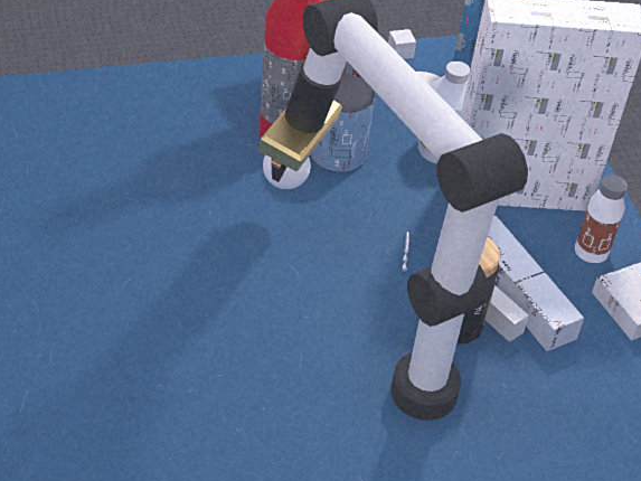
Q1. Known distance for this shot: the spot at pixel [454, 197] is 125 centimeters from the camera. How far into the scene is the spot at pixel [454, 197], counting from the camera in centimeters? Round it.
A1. The depth is 125 centimeters.

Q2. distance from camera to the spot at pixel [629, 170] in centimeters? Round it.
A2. That's 343 centimeters.

